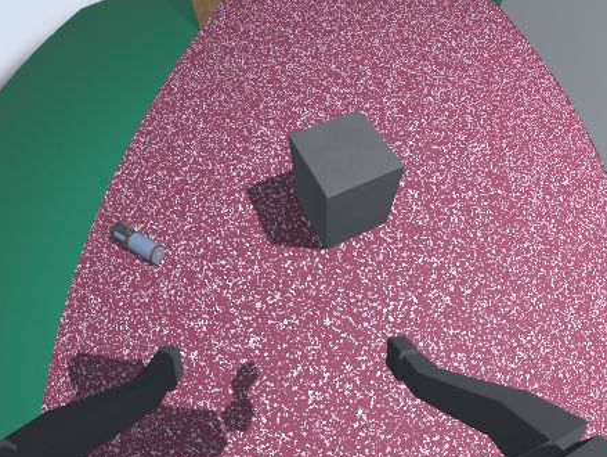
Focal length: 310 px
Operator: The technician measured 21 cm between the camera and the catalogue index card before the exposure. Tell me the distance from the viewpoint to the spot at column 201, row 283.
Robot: I'd estimate 28.7 cm.
